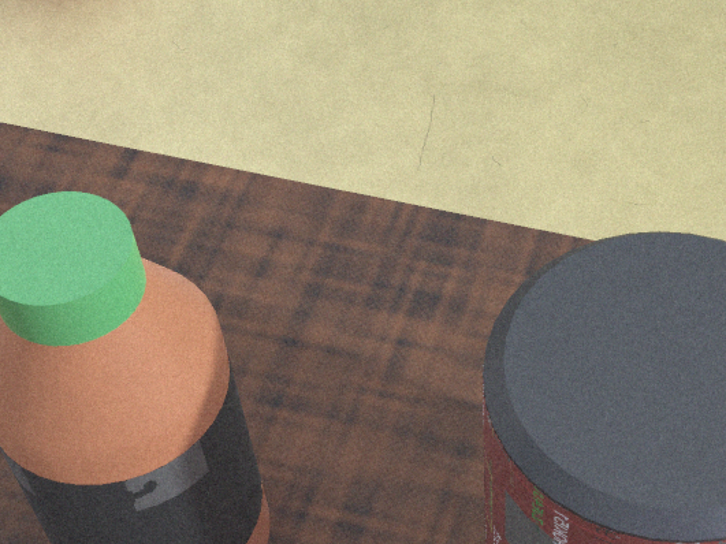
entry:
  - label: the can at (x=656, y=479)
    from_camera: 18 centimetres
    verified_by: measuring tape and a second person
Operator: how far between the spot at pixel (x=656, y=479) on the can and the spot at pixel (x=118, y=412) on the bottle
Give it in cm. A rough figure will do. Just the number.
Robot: 8
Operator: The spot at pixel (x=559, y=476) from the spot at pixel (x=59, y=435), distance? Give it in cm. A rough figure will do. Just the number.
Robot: 8
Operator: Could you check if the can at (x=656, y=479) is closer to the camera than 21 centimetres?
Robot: Yes
